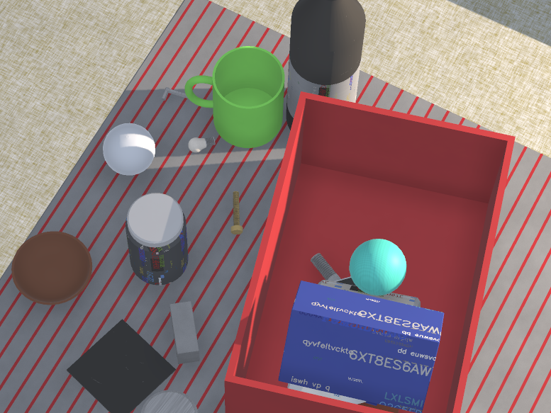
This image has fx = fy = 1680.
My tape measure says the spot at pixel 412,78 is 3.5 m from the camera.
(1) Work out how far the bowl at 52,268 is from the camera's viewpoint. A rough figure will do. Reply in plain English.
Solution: That's 2.5 m.
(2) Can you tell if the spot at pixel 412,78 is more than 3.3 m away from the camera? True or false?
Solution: True.
